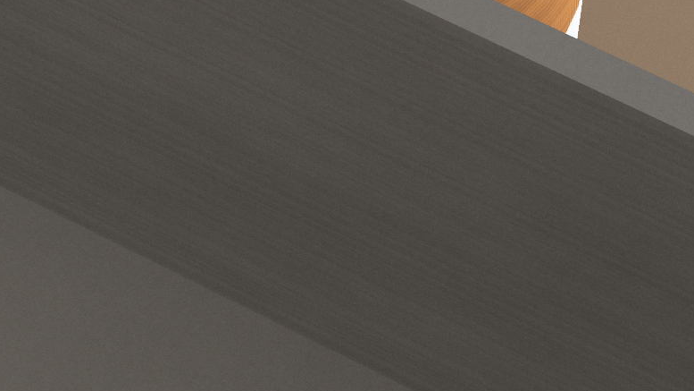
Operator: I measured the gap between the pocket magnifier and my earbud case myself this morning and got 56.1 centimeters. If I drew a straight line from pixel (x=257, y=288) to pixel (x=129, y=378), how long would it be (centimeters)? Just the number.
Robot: 3
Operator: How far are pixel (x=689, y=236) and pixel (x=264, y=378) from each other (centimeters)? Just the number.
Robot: 15
